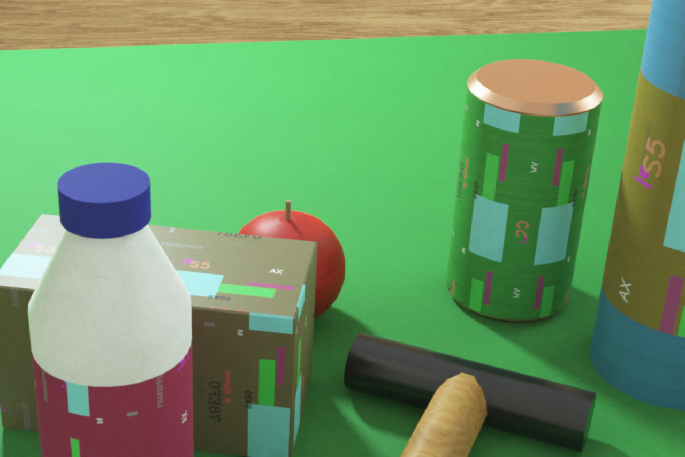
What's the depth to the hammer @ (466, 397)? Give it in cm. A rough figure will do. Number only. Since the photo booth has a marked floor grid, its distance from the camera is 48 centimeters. 48
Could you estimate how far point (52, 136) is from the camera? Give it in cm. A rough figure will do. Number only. 74
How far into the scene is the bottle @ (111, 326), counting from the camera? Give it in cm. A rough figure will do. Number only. 36
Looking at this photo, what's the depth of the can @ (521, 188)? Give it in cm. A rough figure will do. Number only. 54
